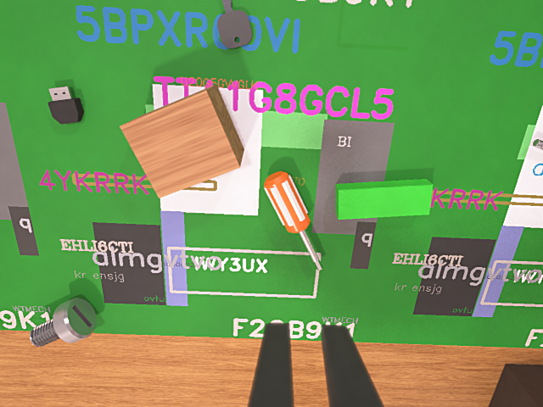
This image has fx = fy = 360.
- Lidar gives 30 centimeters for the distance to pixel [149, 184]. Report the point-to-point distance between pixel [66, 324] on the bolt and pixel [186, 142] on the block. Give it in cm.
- 20 centimeters
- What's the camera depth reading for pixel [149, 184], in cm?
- 30 centimeters
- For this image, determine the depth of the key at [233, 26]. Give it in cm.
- 25.2 centimeters
